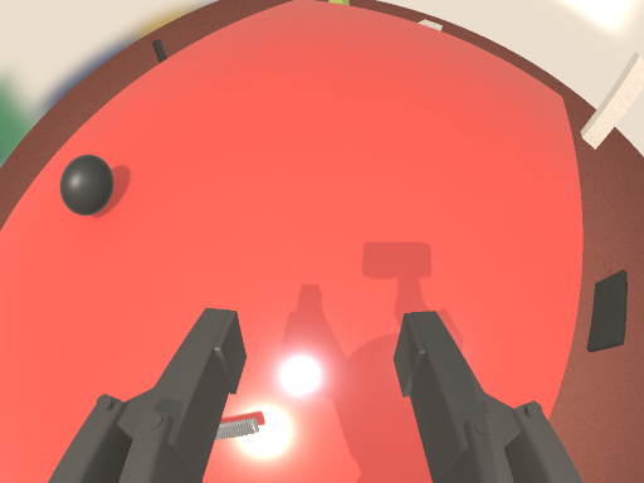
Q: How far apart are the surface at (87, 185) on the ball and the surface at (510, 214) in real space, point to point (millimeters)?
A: around 427 mm
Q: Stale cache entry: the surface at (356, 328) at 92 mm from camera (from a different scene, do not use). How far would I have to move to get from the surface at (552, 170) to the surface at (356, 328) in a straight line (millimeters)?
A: around 345 mm
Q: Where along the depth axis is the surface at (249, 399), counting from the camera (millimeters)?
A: around 162 mm
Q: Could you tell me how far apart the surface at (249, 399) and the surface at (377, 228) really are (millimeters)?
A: around 168 mm
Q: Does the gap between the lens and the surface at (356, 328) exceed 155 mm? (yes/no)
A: yes
